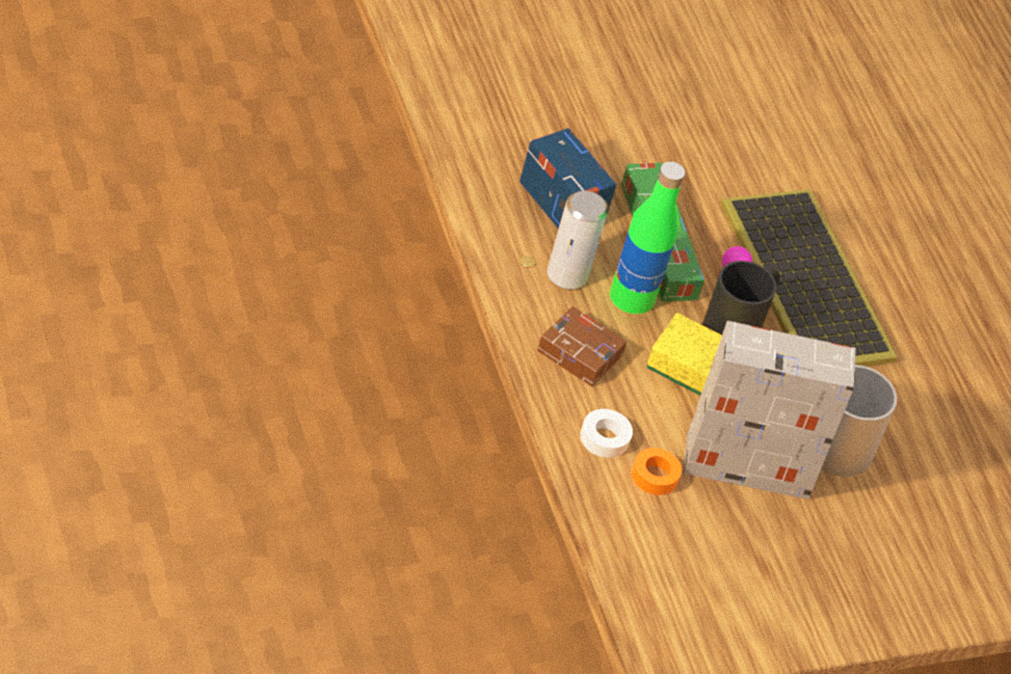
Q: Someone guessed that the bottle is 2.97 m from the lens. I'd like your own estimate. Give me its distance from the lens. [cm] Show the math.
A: Physical size ≈ 5.9 cm
Edge pixels: (628, 230), (673, 244)
Size in the image = √((673 - 628)² + (244 - 230)²) = 47 px
Focal length ≈ 3130 px
Depth = focal length · physical size / size in the image = 3130 · 5.9 / 47 = 392.9 cm
